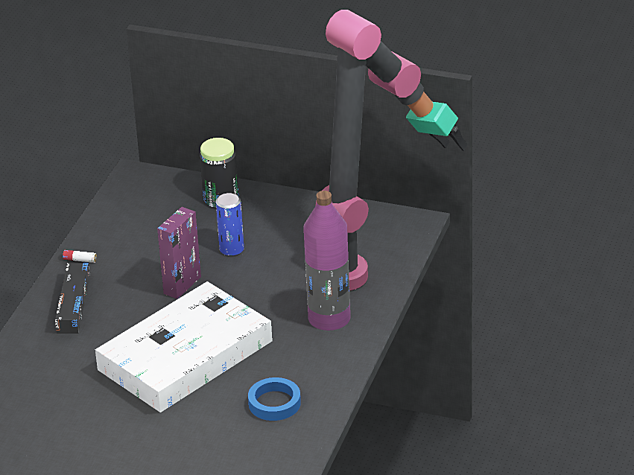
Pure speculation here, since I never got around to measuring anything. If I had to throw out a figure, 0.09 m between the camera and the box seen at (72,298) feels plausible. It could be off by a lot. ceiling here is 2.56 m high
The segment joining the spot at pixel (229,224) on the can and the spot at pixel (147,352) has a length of 0.41 m.
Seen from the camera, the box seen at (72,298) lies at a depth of 5.01 m.
